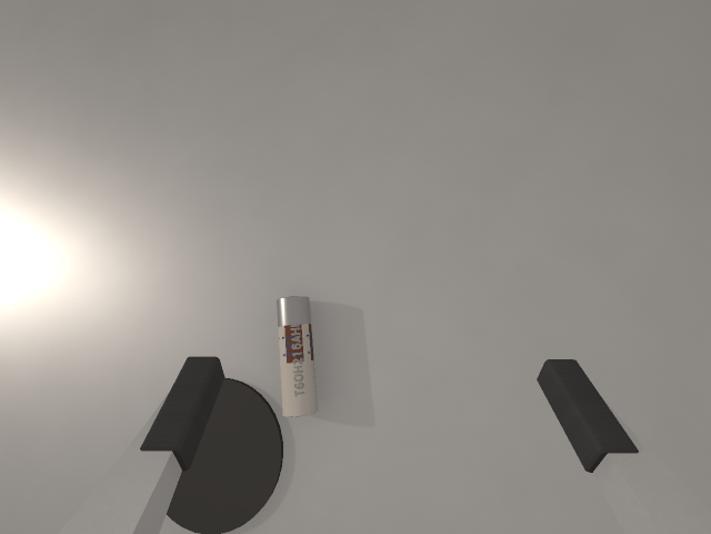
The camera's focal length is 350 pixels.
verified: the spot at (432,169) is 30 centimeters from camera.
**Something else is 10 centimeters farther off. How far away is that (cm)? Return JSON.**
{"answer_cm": 40}

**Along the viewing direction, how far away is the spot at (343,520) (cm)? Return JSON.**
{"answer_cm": 25.3}

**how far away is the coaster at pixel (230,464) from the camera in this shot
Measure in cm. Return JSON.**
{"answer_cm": 26.7}

